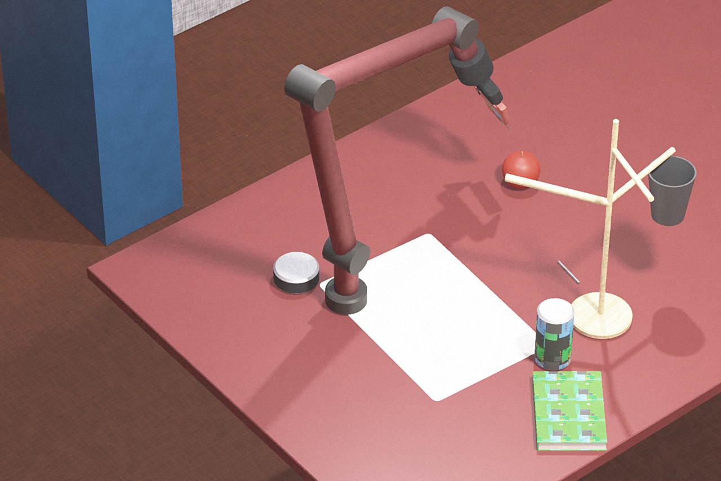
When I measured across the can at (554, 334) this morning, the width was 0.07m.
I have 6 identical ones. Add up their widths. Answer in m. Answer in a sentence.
That would be 0.42m.
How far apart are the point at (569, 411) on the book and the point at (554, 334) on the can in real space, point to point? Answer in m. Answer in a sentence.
It comes to 0.15m.
